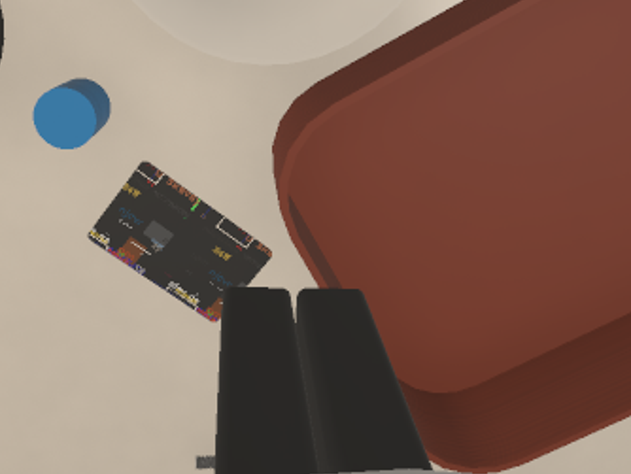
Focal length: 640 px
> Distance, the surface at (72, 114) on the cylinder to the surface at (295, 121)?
That's roughly 10 centimetres.
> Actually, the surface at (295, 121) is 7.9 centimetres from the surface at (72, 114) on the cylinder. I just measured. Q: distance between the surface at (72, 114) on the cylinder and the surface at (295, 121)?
I'll go with the given 7.9 centimetres.
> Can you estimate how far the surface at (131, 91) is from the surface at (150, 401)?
Straight line: 14.2 centimetres.
